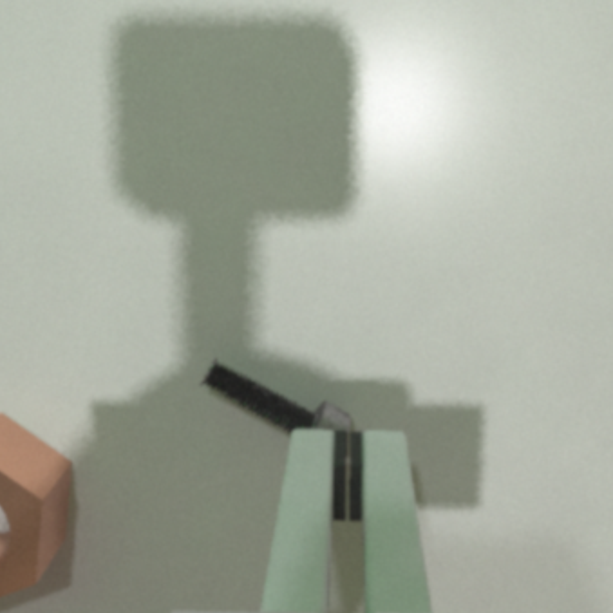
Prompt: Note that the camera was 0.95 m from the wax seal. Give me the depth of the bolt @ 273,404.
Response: 0.188 m.

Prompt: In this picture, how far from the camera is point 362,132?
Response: 0.18 m.

